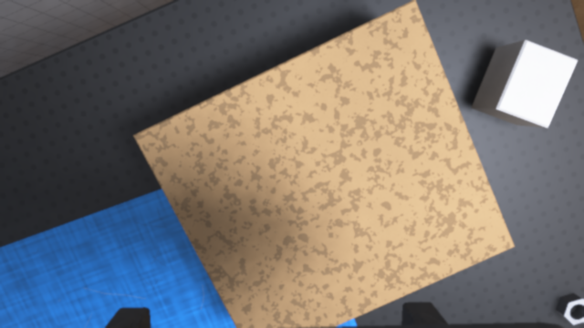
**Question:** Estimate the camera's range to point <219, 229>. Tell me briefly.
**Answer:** Point <219, 229> has a depth from the camera of 19.8 cm.

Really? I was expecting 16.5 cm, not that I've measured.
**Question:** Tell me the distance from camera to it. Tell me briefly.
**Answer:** In camera coordinates, point <219, 229> has a depth of 19.8 cm.

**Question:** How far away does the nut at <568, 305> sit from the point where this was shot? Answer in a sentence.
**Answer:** Seen from the camera, the nut at <568, 305> lies at a depth of 25.8 cm.

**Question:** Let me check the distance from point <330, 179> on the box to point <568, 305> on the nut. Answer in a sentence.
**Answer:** Measured point to point, point <330, 179> on the box and point <568, 305> on the nut are 19 cm apart.

